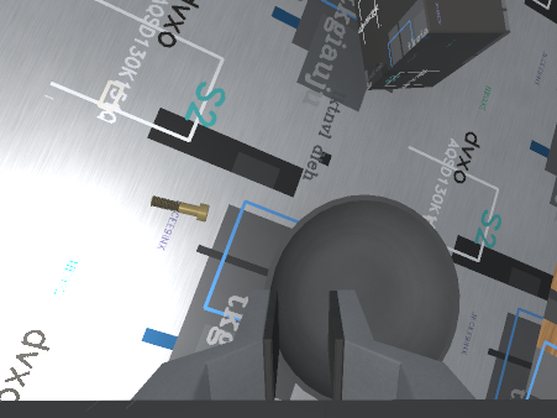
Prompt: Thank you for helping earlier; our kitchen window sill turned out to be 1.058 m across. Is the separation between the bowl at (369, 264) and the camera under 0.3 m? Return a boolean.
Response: true

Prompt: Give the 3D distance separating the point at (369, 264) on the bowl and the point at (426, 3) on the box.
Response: 0.136 m

